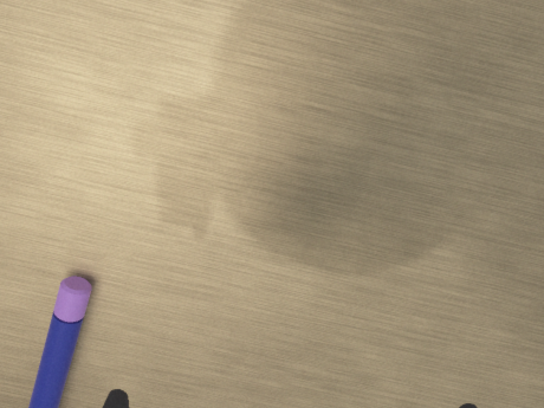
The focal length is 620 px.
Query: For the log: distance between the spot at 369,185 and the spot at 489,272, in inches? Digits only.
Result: 2
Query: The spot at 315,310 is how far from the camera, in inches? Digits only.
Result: 8.1
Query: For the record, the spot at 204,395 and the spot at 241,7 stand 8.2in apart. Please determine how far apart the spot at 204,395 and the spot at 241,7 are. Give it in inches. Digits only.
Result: 8.2
